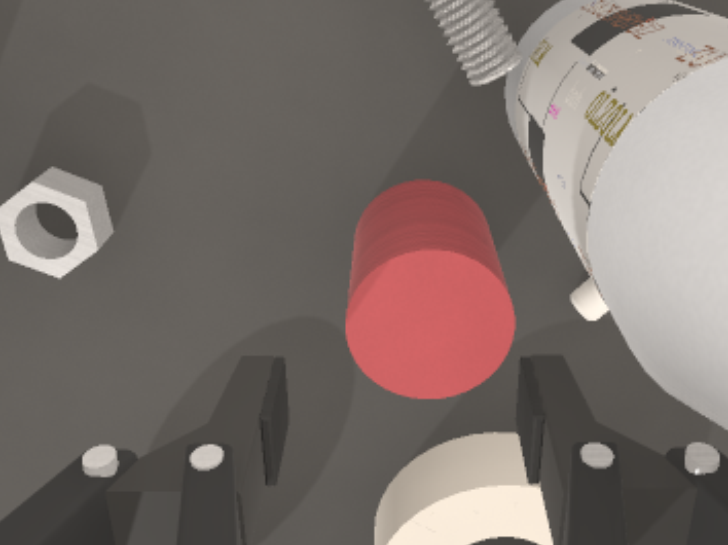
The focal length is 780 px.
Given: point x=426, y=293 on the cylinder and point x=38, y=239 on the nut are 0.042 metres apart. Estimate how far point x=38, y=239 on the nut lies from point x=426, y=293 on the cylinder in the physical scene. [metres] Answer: 0.042 metres
